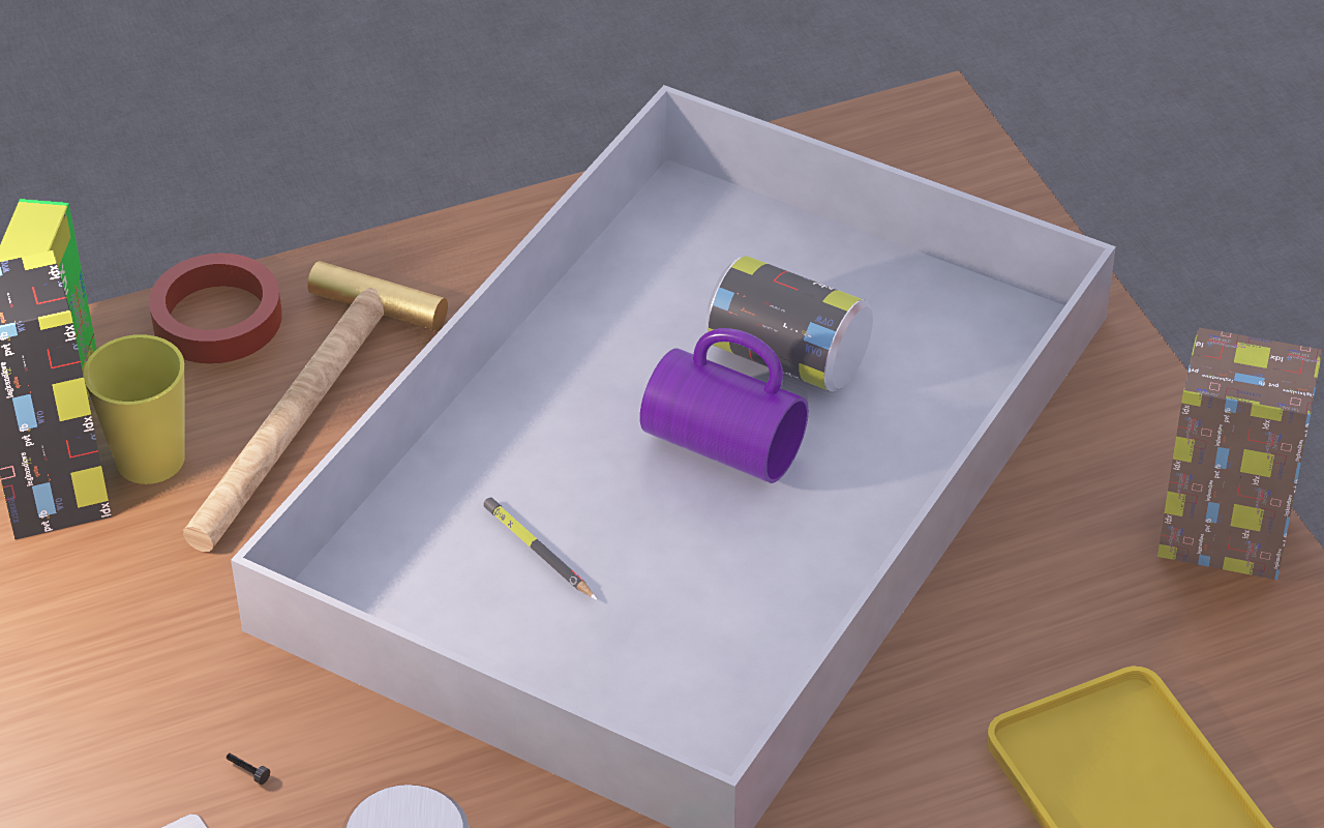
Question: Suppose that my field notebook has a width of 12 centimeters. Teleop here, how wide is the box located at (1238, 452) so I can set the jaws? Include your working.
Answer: Distance ≈ 211.7 cm
Opposite edges: (1175, 441), (1300, 464)
Span in pixels = √((1300 − 1175)² + (464 − 441)²) = 127 px
Focal length ≈ 3050 px
Real span = distance × span in pixels ÷ focal length = 211.7 × 127 ÷ 3050 = 8.8 cm
